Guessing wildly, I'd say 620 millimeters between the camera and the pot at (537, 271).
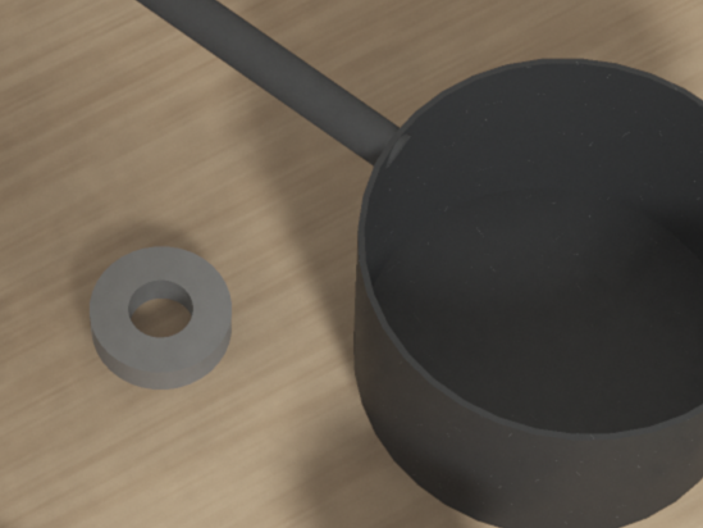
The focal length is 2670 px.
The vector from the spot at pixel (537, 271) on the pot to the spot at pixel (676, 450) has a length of 162 millimeters.
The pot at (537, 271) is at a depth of 1345 millimeters.
